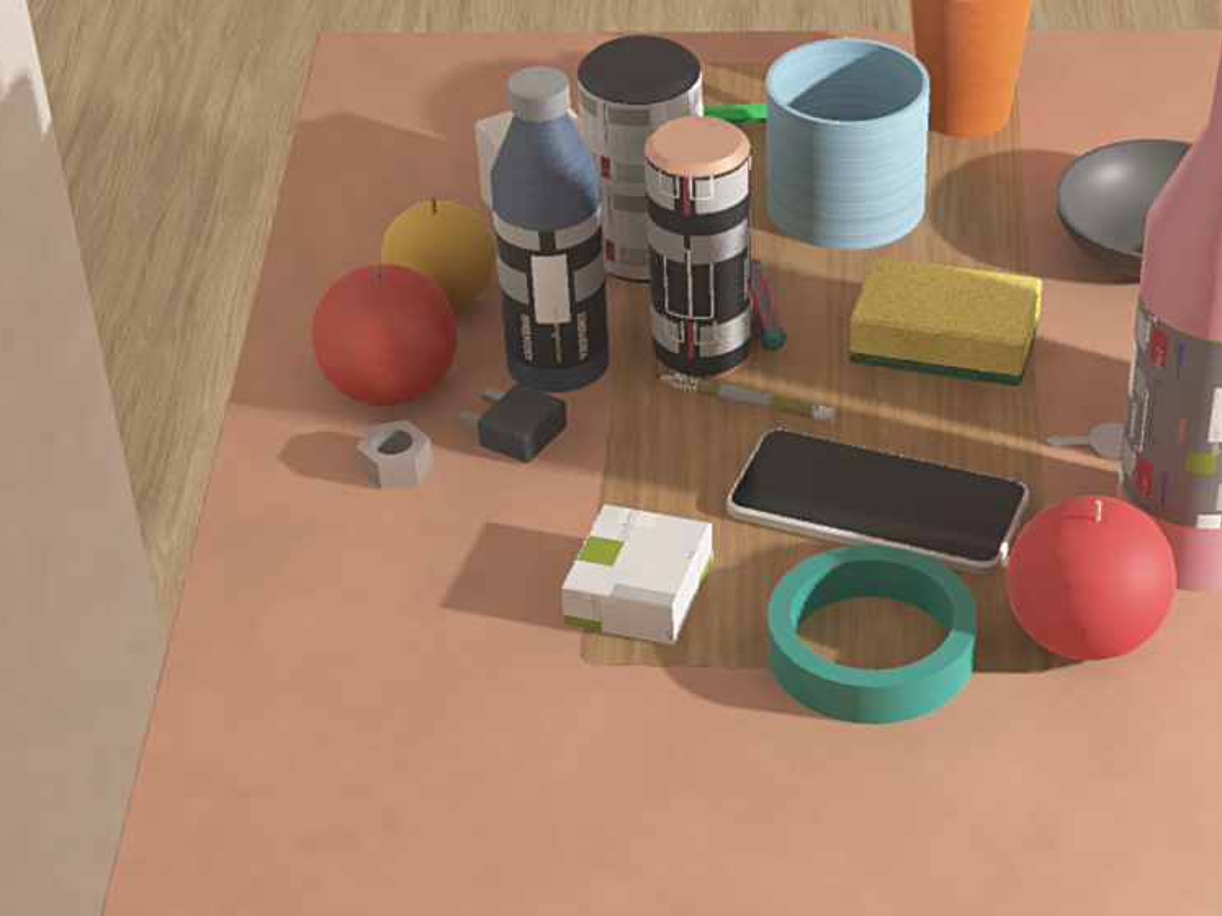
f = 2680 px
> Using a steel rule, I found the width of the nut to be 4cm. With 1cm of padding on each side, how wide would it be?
6cm
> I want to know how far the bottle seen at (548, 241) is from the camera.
149cm
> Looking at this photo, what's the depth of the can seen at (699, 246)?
150cm
